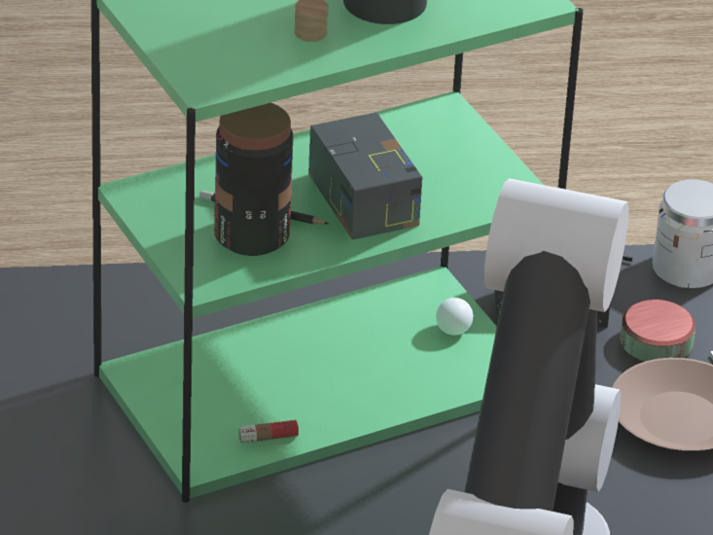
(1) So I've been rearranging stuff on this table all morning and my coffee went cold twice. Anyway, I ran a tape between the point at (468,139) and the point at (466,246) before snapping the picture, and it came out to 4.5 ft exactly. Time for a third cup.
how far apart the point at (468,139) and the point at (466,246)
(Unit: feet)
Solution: 4.5 ft
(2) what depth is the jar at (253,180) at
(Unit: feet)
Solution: roughly 11.9 ft
